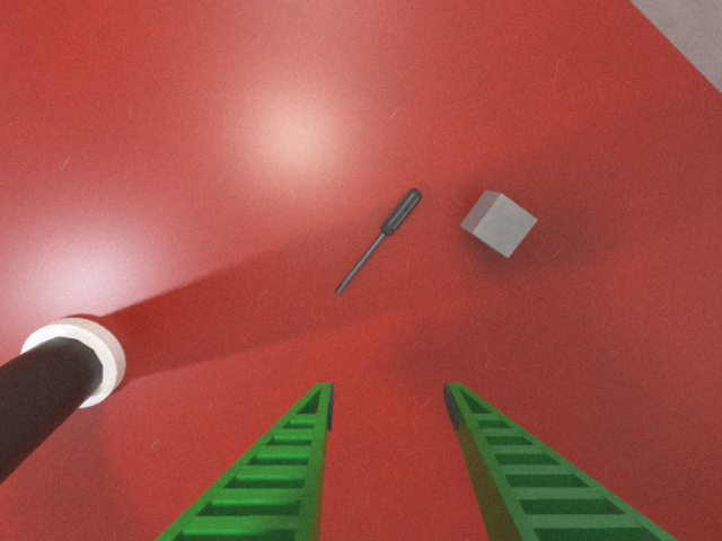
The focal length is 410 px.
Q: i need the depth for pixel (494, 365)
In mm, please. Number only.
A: 432
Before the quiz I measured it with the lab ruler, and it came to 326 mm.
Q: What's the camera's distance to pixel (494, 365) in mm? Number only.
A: 326
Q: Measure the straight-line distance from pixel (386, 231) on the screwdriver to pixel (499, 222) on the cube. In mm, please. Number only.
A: 75
